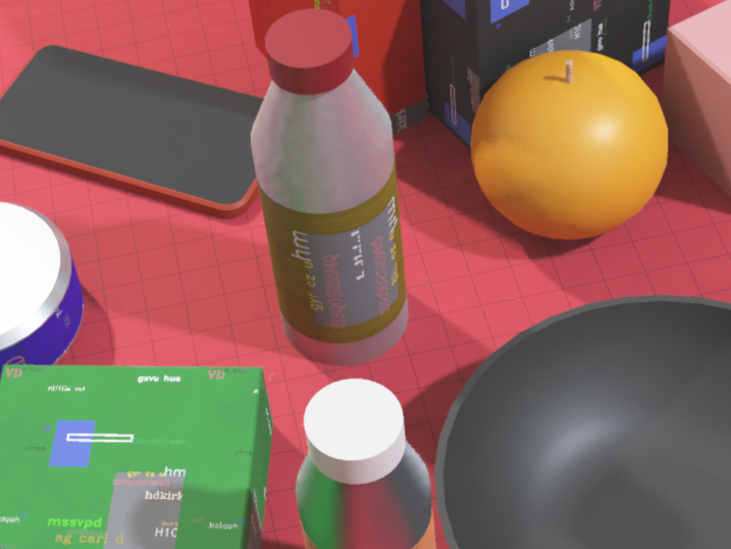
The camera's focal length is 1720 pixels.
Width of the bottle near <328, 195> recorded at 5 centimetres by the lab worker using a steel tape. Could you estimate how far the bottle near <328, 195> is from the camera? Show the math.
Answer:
True size = 5.0 cm (your figure)
Endpoints: (260, 194), (396, 179)
Apparent size = sqrt((396 - 260)^2 + (194 - 179)^2) = 137 px
Distance from the camera = focal length * true size / apparent size = 1720 * 5.0 / 137 = 62.8 cm
